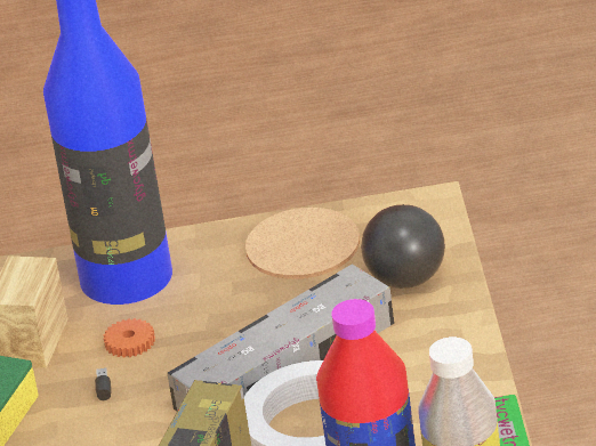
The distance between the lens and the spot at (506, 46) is 4.34 metres.
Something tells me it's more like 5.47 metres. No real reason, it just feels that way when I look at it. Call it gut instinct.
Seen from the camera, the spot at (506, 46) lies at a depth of 4.34 metres.
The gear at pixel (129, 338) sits 2.71 metres from the camera.
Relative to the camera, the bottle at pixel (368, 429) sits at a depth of 2.43 metres.
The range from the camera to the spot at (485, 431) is 2.41 metres.
